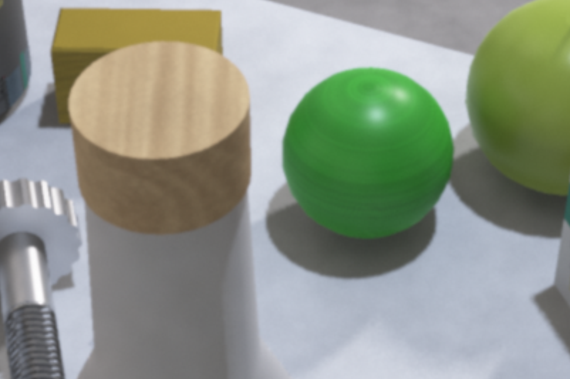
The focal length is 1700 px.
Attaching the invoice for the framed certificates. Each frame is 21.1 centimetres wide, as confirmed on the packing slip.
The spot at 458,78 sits 75.7 centimetres from the camera.
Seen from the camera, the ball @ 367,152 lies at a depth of 63.8 centimetres.
